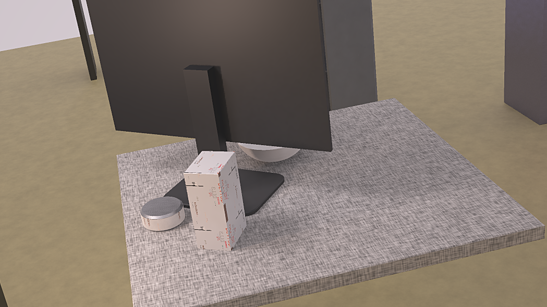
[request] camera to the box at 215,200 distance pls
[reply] 1.28 m
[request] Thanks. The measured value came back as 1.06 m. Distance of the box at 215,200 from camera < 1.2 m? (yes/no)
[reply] yes
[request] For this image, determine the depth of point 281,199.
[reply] 1.22 m
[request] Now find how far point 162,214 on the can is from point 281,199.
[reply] 0.2 m
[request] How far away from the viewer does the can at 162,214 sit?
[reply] 1.16 m
